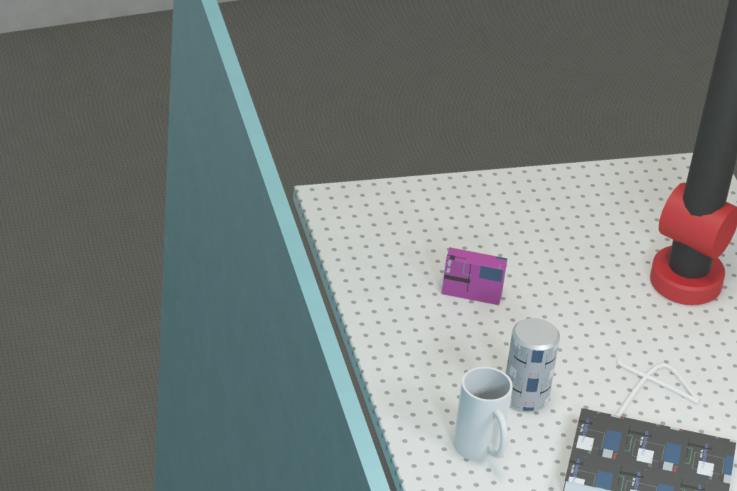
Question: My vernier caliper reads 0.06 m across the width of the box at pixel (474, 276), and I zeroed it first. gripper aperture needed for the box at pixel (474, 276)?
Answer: Edge to edge, the box at pixel (474, 276) spans 0.06 m.

